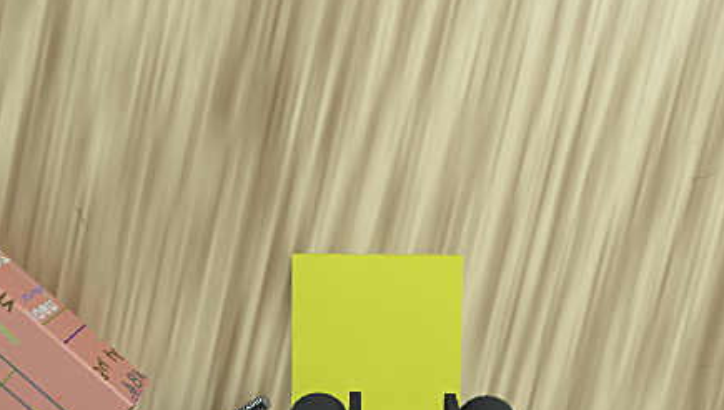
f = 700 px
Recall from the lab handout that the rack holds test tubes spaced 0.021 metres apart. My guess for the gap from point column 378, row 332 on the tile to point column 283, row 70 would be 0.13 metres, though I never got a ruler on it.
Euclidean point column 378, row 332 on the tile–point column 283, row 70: 0.102 metres
